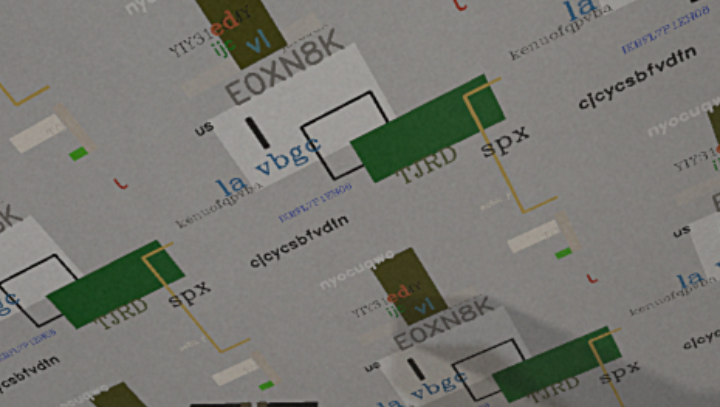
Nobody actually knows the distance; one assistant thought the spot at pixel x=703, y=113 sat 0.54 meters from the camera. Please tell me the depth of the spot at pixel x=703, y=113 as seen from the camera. 0.151 meters or so.
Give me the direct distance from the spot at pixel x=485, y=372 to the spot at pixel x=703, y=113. I'd say 0.066 meters.
